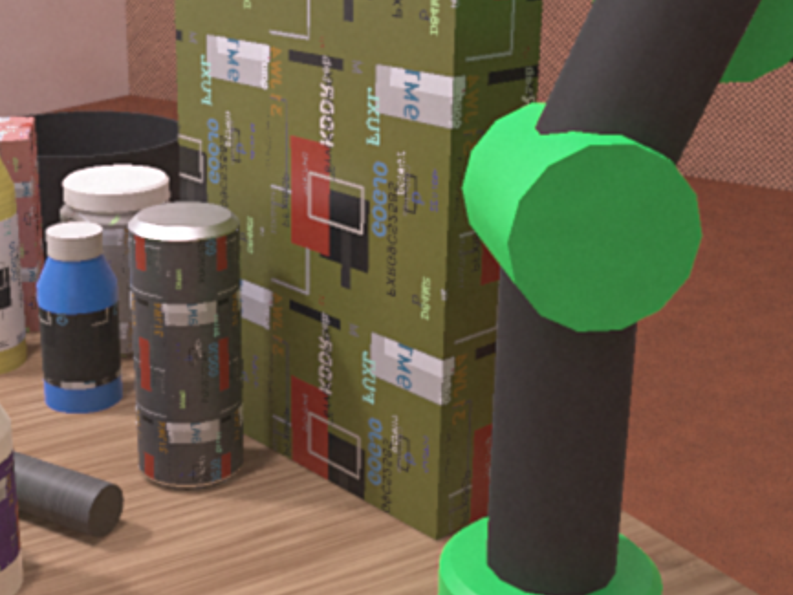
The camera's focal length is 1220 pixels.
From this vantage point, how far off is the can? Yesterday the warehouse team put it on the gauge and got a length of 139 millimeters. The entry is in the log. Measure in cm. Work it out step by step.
Physical size = 13.9 cm (given)
Opposite edges: (182, 204), (192, 489)
Size in the image = √((192 - 182)² + (489 - 204)²) = 285 px
Distance = focal length · physical size / size in the image = 1220 · 13.9 / 285 = 59.5 cm
